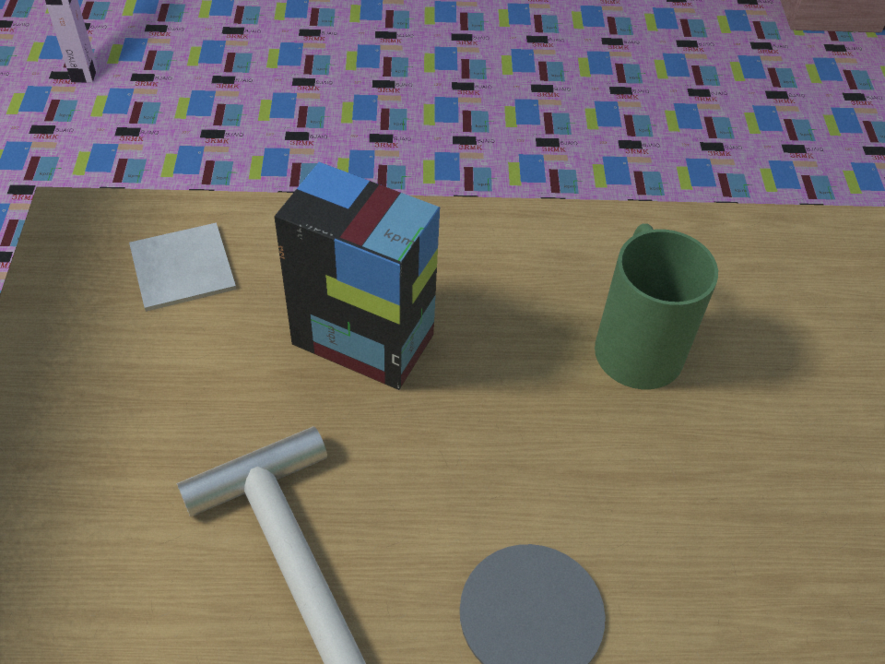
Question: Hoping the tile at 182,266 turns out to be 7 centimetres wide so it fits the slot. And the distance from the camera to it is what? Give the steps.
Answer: Real size ≈ 7.8 cm
Endpoints: (137, 276), (225, 255)
Apparent size = √((225 - 137)² + (276 - 255)²) = 90 px
Focal length ≈ 1000 px
Distance = focal length × real size / apparent size = 1000 × 7.8 / 90 = 86.7 cm
